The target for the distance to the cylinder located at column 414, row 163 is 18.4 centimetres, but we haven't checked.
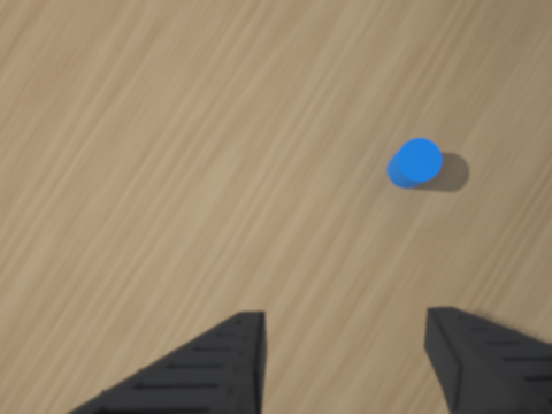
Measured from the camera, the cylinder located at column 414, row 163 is 19.2 centimetres away.
